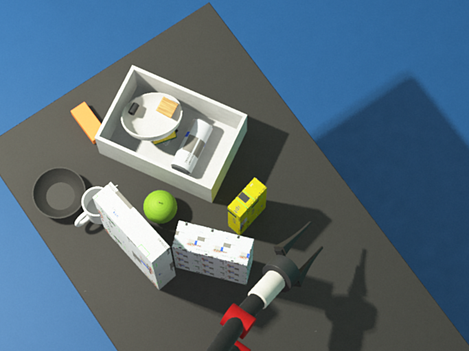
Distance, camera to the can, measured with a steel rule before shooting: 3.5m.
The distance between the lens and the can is 3.5m.
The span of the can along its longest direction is 0.15m.
